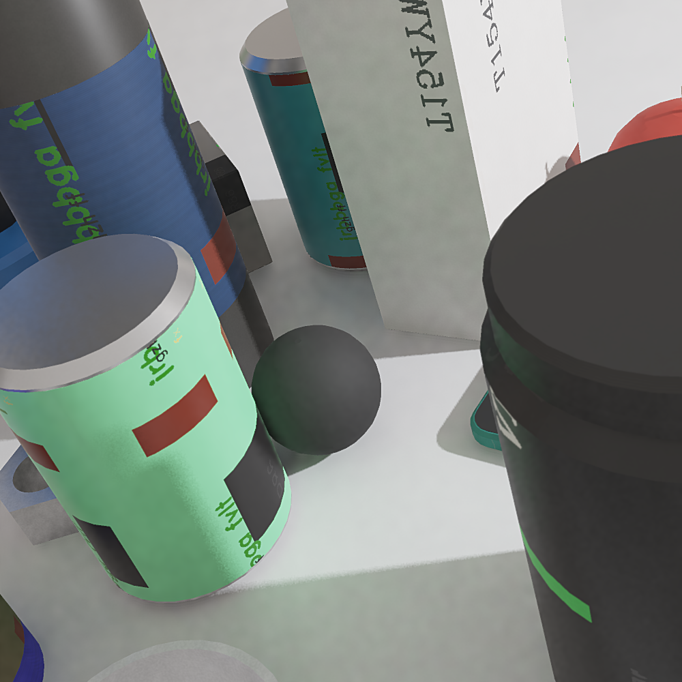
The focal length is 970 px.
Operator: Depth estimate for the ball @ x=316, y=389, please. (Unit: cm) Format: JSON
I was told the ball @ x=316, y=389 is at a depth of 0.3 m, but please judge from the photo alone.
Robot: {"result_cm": 34.3}
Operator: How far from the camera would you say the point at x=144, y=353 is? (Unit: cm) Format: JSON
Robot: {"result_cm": 27.5}
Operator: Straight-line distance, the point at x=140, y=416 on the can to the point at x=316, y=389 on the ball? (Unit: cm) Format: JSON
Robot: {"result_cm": 7.8}
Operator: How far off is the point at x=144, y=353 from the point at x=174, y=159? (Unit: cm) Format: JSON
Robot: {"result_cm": 11}
